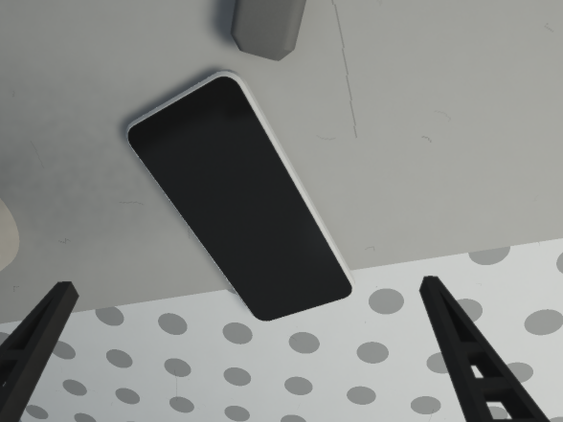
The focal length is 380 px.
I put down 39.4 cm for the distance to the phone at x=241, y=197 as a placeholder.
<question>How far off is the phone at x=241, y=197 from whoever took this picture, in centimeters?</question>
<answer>Depth: 21.3 cm.</answer>
